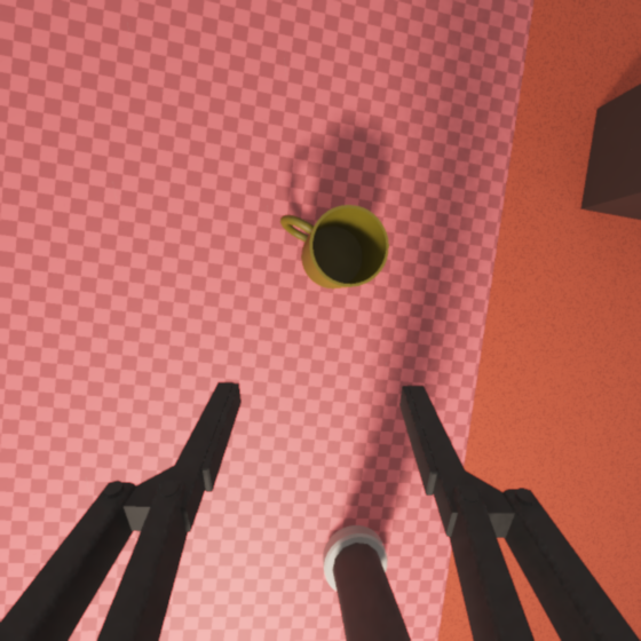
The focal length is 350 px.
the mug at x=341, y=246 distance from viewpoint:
46 centimetres
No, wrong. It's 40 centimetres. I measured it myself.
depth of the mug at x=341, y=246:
40 centimetres
